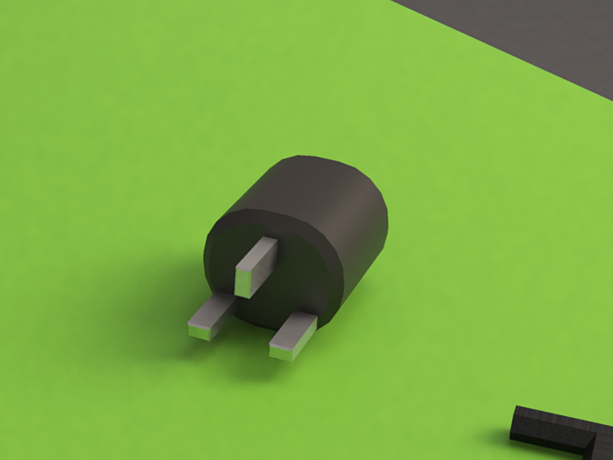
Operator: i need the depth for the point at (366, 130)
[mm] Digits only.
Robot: 512
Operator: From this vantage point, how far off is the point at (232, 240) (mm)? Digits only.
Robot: 377
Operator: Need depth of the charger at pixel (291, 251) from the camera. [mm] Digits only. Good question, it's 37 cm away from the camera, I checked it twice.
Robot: 370
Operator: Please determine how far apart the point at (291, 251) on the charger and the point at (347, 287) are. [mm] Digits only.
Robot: 18
